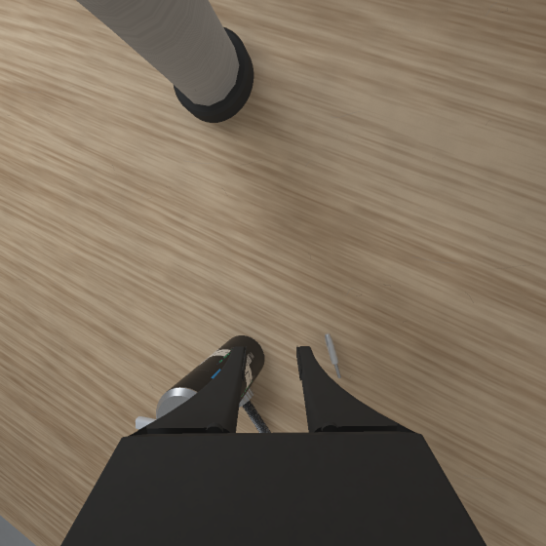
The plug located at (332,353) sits 299 millimeters from the camera.
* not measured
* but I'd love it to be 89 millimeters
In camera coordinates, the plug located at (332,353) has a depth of 299 millimeters.
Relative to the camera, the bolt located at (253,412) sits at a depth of 321 millimeters.
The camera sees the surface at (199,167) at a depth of 326 millimeters.
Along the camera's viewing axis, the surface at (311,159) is 292 millimeters out.
